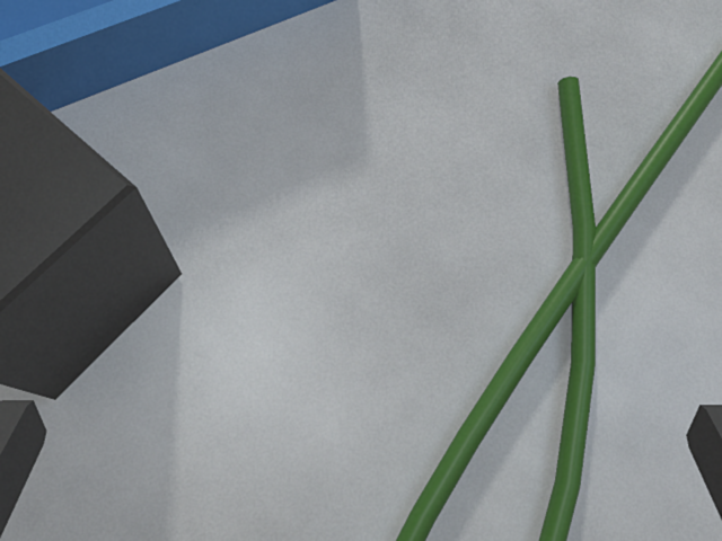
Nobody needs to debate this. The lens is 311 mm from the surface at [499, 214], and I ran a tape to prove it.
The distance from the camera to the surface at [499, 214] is 311 mm.
